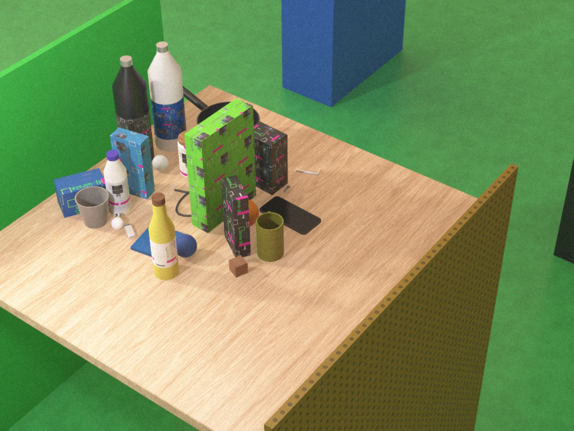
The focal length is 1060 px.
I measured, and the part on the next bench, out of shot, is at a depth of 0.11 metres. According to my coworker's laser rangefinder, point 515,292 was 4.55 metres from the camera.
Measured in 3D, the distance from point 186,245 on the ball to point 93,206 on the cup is 0.37 metres.
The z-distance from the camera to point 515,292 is 4.55 metres.
